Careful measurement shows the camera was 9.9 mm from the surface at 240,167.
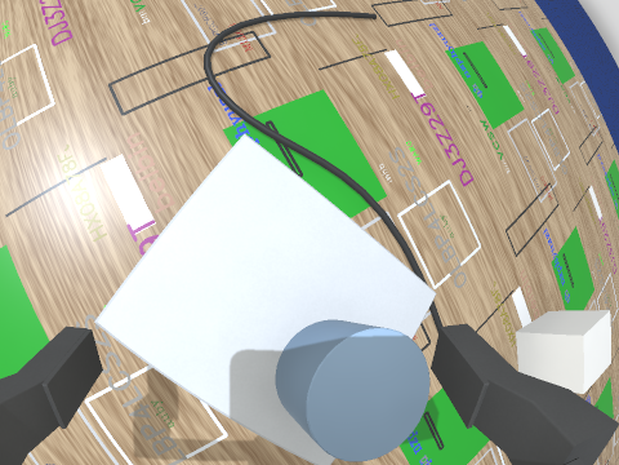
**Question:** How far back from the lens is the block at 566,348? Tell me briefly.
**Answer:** The depth is 19.4 cm.

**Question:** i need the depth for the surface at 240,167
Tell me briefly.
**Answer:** That 9.9 mm doesn't fit this picture. I'd estimate 9.9 cm.

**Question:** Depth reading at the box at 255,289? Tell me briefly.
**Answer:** About 9.5 cm.

